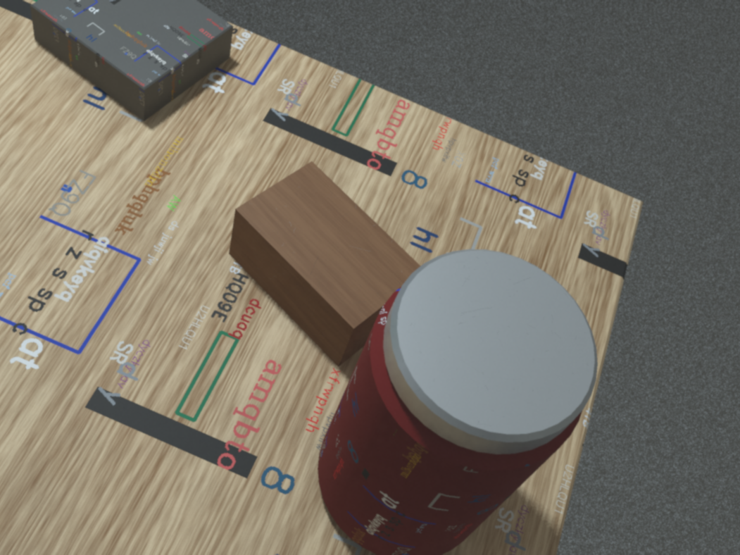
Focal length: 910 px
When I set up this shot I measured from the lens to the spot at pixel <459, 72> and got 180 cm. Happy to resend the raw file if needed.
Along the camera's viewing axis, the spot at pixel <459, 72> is 180 cm out.
